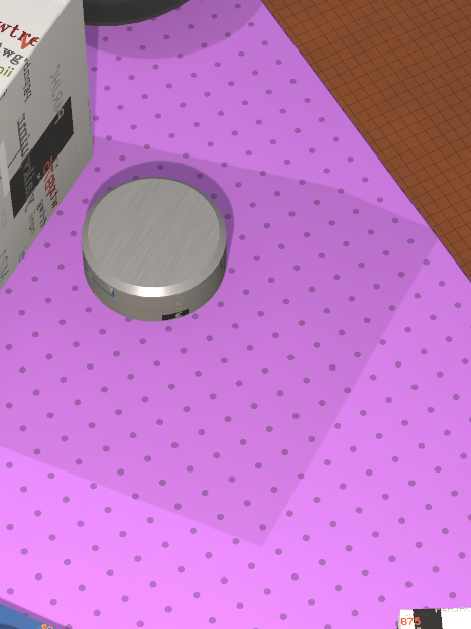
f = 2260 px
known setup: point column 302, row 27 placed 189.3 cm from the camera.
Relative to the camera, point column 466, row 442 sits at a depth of 107.1 cm.
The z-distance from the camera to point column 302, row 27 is 189.3 cm.
